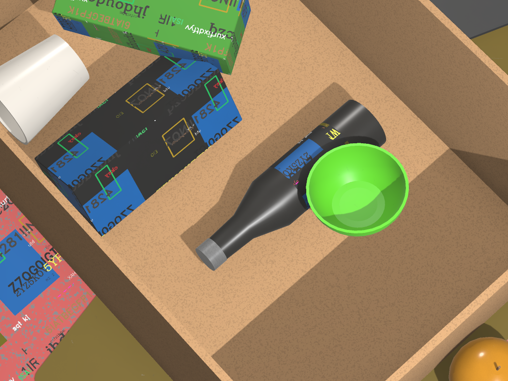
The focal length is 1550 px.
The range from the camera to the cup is 5.3 feet.
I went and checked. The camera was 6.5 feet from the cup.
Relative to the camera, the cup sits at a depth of 6.5 feet.
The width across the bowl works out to 0.4 feet.
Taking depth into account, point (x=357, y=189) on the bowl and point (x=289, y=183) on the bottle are 0.3 feet apart.
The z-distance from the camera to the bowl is 6.5 feet.
